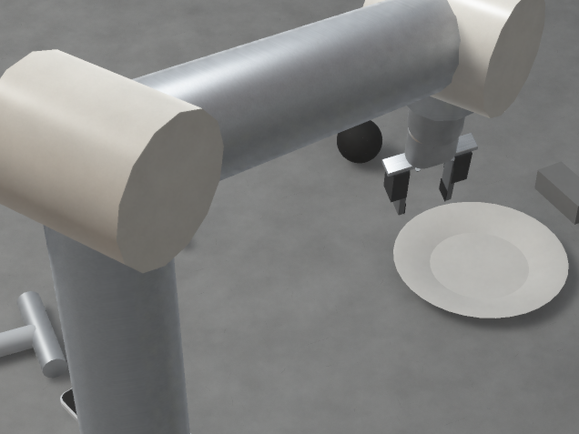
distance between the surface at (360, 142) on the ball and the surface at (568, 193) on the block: 25.5 centimetres
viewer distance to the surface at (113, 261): 82.7 centimetres
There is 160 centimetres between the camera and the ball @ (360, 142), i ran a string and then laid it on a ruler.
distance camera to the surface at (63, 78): 78 centimetres
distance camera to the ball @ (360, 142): 160 centimetres
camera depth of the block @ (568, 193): 155.3 centimetres
